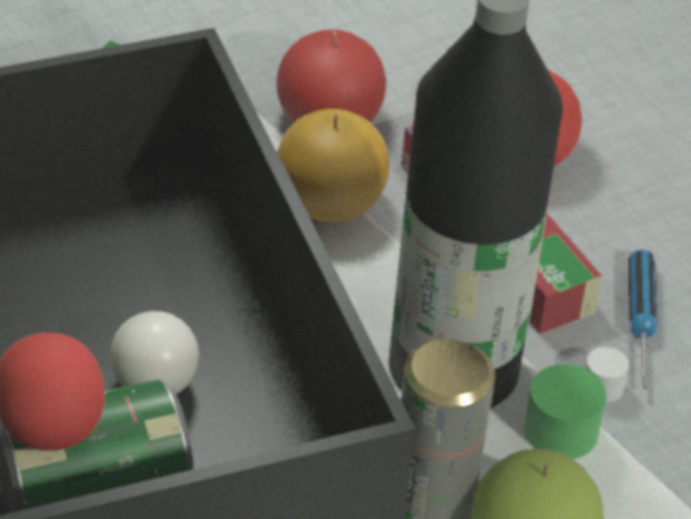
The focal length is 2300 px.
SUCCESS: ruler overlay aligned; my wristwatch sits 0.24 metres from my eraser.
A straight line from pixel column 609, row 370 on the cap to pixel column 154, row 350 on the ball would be 0.3 metres long.
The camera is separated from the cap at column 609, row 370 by 1.5 metres.
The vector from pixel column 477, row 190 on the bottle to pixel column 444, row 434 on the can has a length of 0.14 metres.
